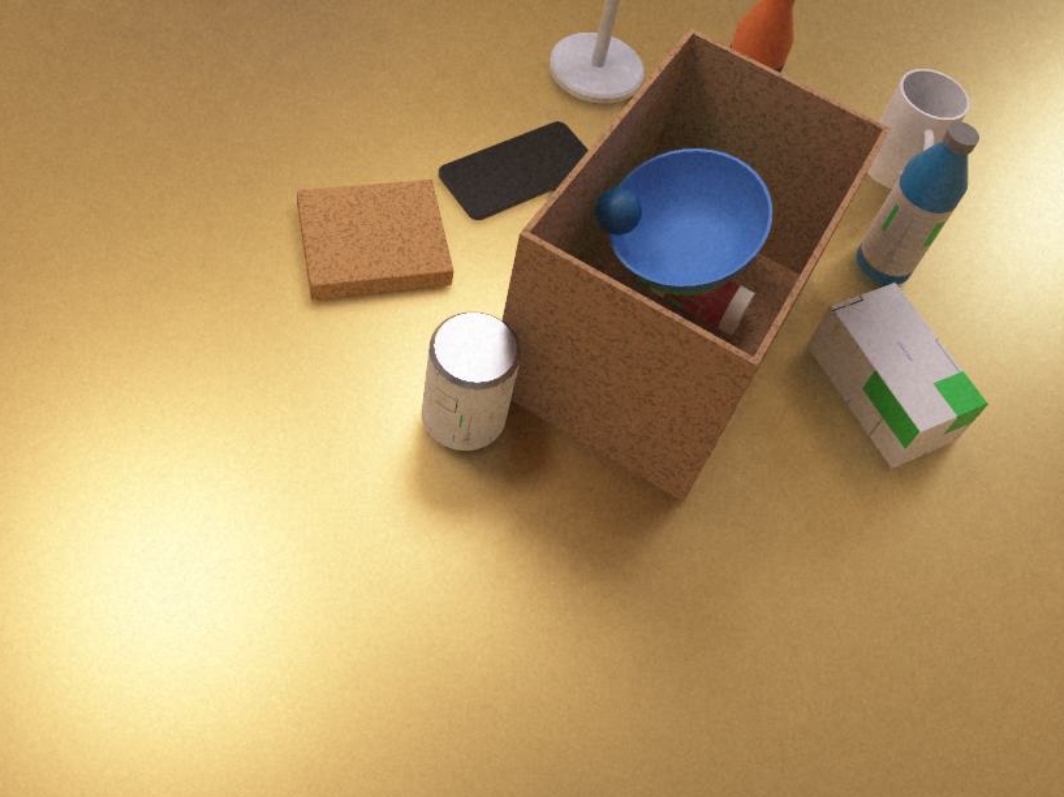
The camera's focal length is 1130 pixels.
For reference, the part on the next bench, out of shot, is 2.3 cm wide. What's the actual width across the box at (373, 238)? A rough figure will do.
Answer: about 13 cm
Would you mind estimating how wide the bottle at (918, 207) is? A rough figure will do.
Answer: about 6 cm
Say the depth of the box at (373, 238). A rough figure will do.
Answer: about 106 cm
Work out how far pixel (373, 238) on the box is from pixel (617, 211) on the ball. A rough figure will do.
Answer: about 26 cm
